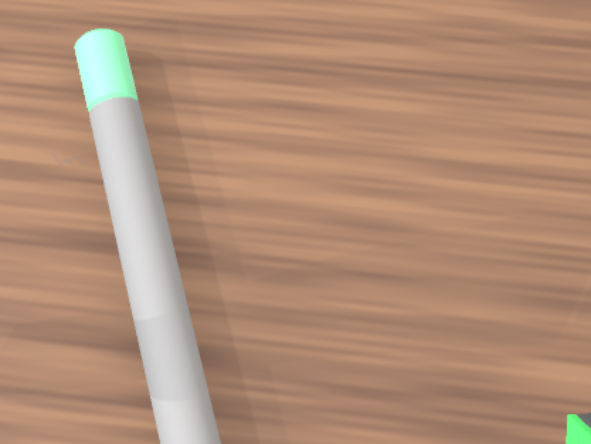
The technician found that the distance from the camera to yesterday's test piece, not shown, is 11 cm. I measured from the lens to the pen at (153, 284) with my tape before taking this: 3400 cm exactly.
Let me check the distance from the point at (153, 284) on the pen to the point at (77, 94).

4.3 cm

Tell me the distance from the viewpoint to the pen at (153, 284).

That 3400 cm doesn't fit this picture. I'd estimate 15.3 cm.

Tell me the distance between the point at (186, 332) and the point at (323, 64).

5.9 cm

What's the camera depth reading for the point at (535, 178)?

17.5 cm

